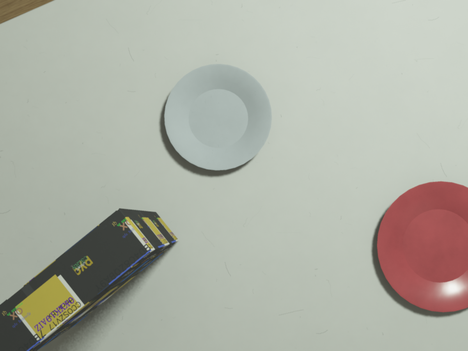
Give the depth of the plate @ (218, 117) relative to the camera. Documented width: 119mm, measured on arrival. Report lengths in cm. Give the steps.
Actual size ~ 11.9 cm (your figure)
Edges: (170, 93), (265, 140)
Apparent size = sqrt((265 - 170)**2 + (140 - 93)**2) = 106 px
Focal length ~ 590 px
Distance = focal length * actual size / apparent size = 590 * 11.9 / 106 = 66.2 cm
